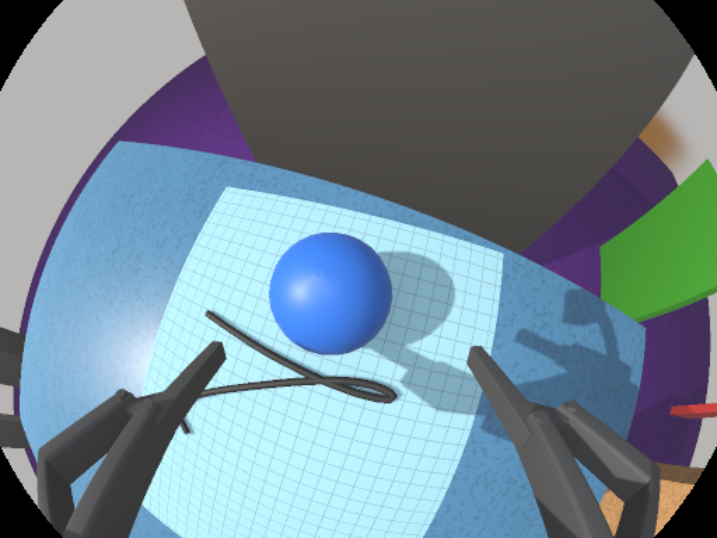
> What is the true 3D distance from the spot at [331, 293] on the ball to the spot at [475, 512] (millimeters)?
209 millimetres
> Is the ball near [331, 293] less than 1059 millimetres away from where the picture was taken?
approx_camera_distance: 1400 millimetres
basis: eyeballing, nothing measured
Yes
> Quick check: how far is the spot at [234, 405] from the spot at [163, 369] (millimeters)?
83 millimetres
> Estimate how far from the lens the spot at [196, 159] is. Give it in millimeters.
251 millimetres
